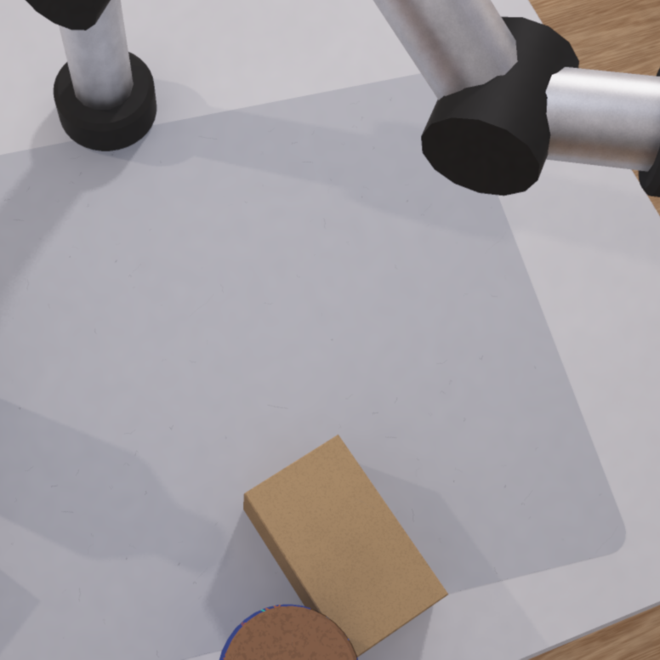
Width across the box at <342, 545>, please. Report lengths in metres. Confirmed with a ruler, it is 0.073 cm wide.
About 0.073 m, going by the photo. Is 0.073 cm a typo?

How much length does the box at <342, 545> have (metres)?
0.112 m

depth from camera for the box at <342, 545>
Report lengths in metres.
0.599 m

